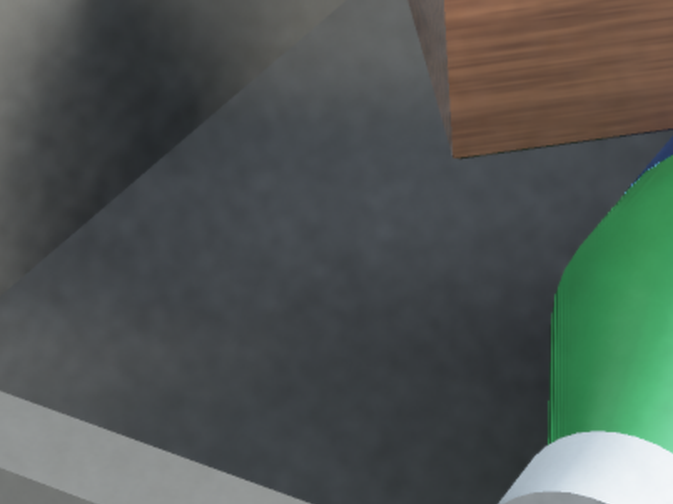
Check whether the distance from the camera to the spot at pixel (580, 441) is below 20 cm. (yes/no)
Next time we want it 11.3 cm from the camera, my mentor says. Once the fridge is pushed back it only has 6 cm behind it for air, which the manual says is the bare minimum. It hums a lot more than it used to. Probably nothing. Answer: No.
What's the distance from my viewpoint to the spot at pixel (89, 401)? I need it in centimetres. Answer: 37.8 cm.
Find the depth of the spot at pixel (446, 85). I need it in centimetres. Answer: 35 cm.
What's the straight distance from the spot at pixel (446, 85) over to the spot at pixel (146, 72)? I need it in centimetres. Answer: 8.4 cm.
